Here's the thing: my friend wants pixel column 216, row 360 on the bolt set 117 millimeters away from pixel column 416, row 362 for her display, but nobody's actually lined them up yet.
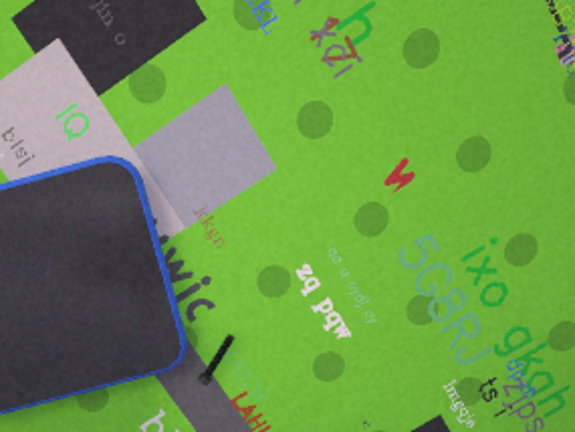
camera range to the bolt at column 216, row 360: 156 millimeters
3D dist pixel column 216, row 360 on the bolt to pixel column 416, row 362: 76 millimeters
